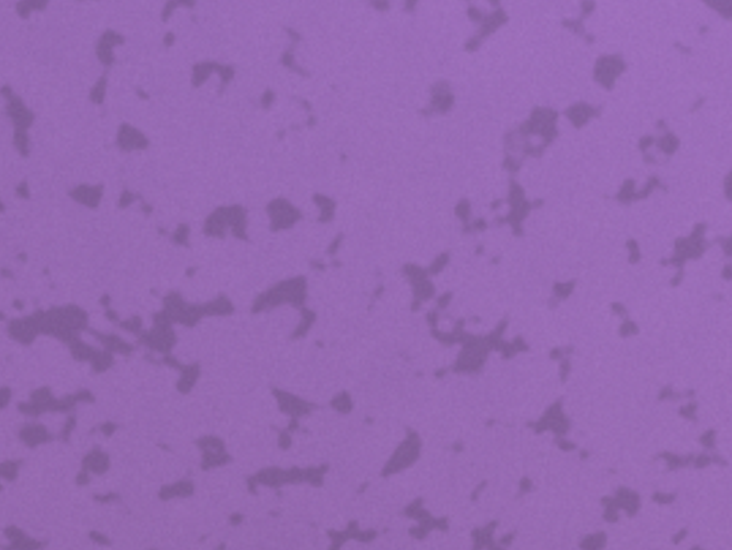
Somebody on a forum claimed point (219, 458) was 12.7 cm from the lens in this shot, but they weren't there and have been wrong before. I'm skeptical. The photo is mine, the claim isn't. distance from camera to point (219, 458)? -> 12.8 cm
